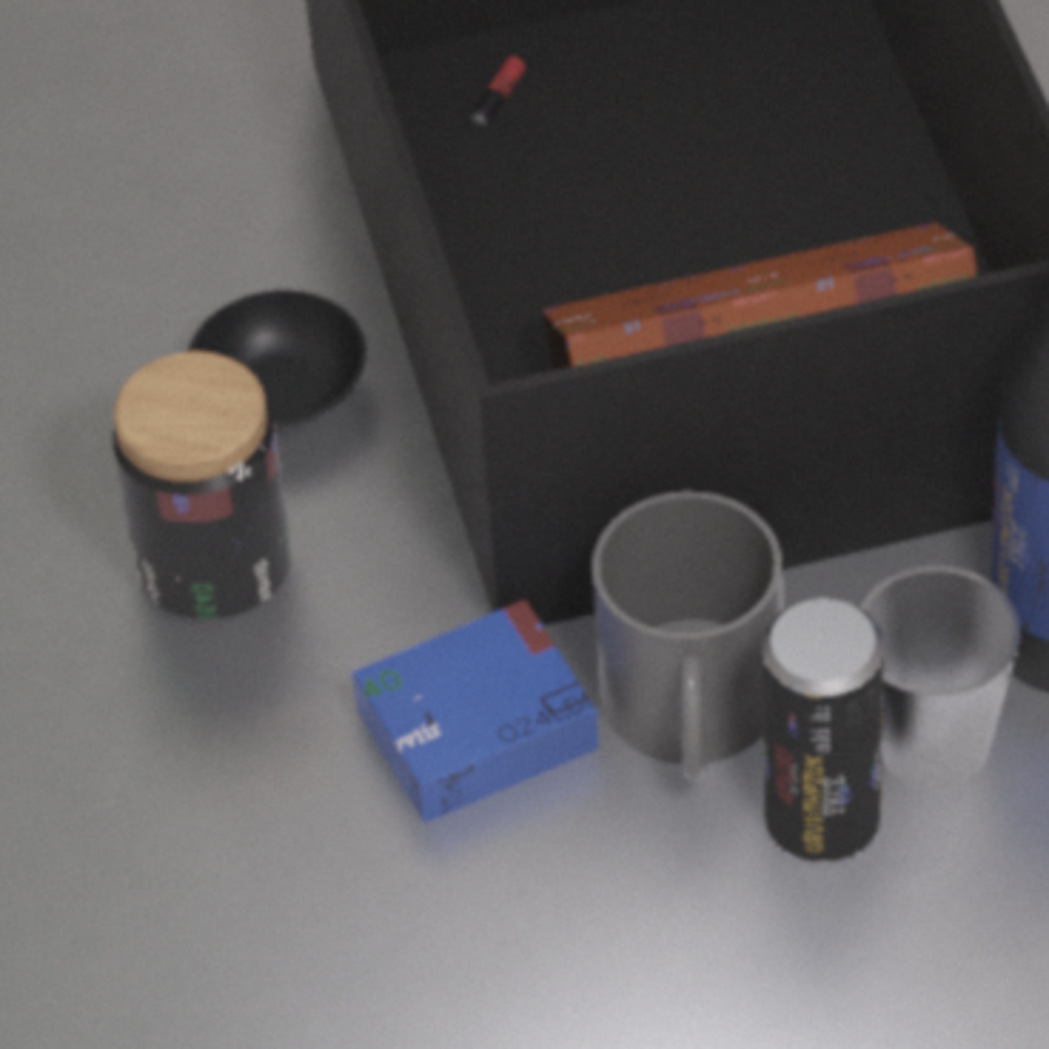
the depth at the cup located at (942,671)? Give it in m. 2.04
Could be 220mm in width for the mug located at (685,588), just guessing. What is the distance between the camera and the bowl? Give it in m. 2.18
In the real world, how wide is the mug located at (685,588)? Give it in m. 0.08
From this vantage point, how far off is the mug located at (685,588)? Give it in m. 2.06
